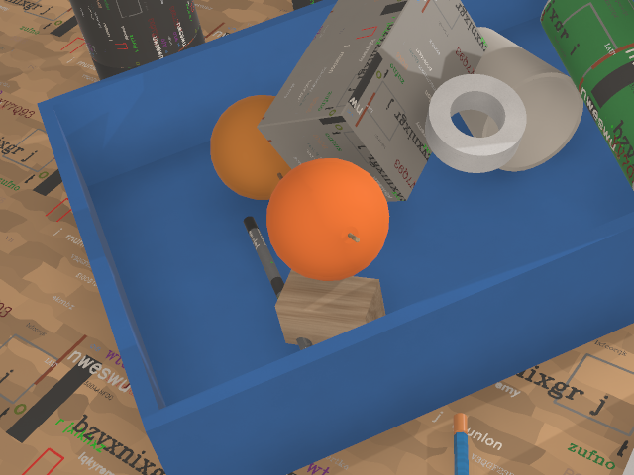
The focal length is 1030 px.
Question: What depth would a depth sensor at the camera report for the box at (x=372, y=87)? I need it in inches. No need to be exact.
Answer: 23

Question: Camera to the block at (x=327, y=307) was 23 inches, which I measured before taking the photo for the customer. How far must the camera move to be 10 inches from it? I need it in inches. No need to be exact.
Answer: 13

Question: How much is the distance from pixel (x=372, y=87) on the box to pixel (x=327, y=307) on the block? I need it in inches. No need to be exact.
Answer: 5

